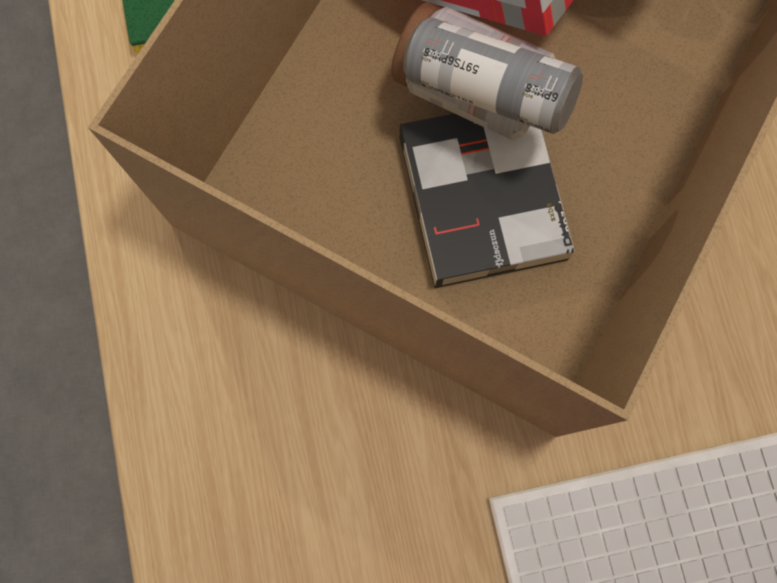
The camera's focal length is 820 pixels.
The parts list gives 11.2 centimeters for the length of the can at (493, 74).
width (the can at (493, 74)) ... 4.2 centimeters
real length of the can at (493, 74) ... 11.2 centimeters
